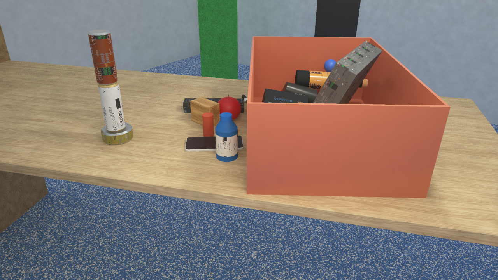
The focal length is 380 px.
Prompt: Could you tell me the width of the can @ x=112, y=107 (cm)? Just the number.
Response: 5.3

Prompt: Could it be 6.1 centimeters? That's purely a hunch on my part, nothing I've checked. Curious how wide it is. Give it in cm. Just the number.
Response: 5.3

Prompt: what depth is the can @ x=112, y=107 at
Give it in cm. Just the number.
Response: 102.6

